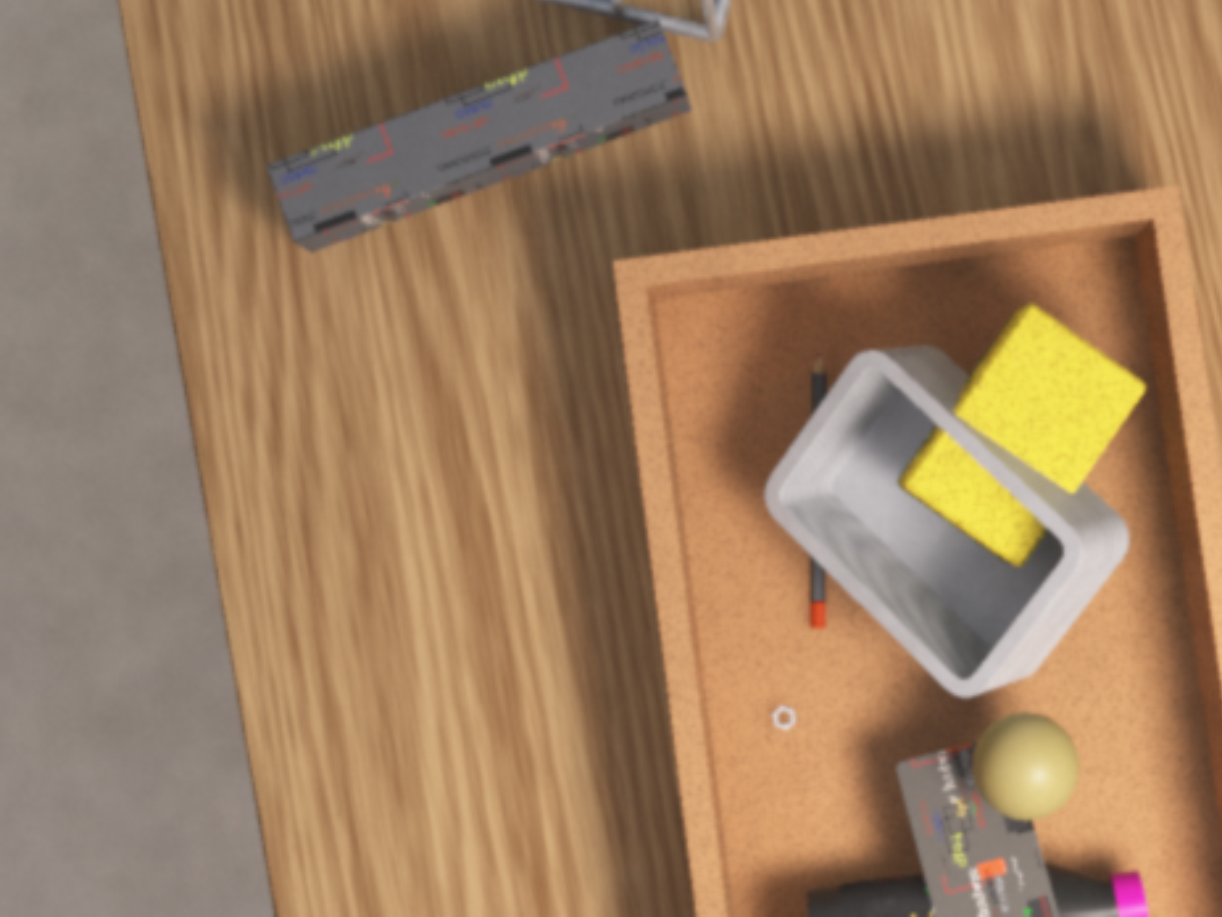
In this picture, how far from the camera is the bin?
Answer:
approximately 49.1 inches
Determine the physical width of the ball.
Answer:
approximately 1.8 inches
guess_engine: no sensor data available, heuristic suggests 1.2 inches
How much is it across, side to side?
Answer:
approximately 1.8 inches
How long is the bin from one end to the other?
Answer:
approximately 5.9 inches
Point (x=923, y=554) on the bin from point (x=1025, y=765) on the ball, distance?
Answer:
approximately 4.7 inches
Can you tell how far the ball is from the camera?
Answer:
approximately 46.2 inches
